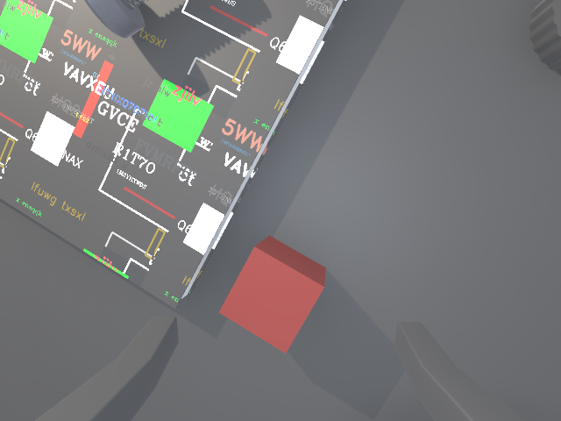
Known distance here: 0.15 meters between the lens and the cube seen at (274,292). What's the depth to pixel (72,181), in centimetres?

18.5 cm

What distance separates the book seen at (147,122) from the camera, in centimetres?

17.5 cm

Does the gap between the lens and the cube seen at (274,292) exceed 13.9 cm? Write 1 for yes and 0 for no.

1

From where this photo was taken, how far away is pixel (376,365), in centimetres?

18.2 cm

